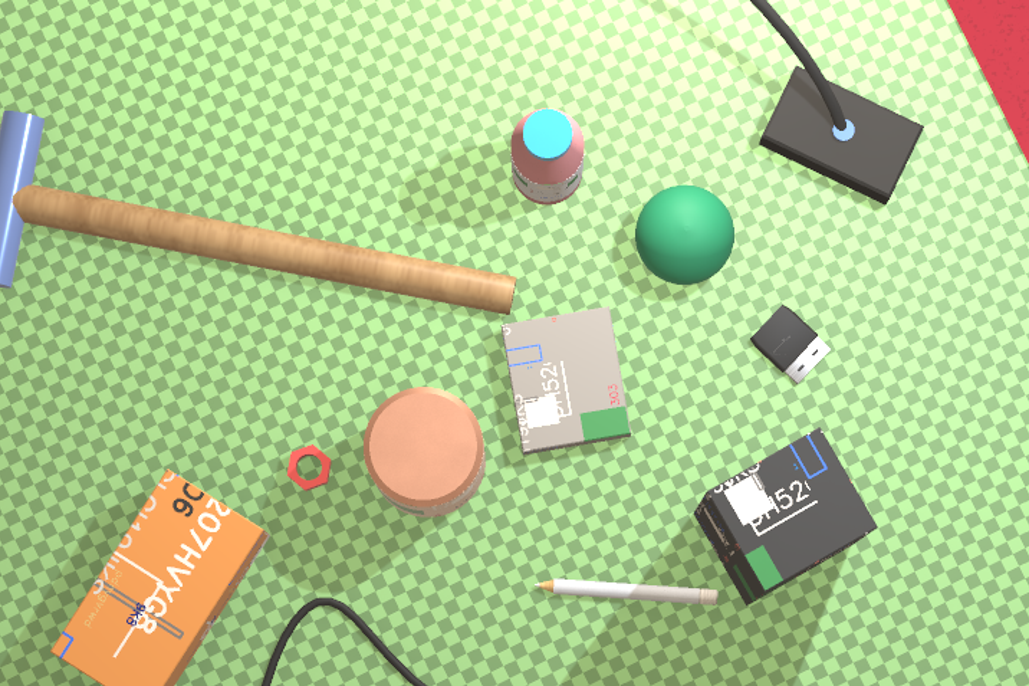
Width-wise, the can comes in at 0.07 m.
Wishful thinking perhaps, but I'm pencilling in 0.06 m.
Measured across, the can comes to 0.07 m.
